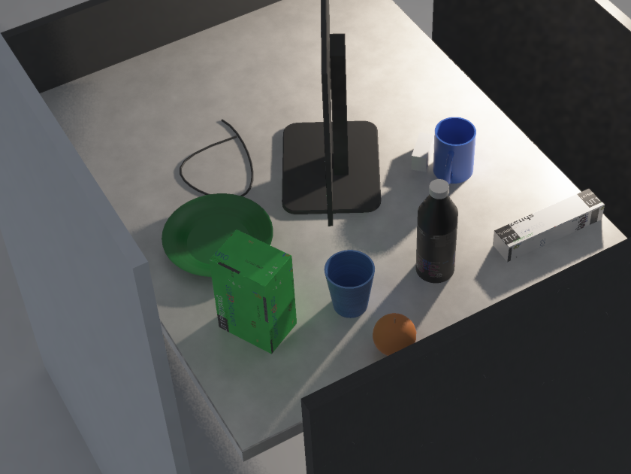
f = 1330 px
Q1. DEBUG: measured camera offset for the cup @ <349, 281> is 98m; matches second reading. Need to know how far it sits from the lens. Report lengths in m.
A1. 98m can't be right. It looks like about 2.13m.

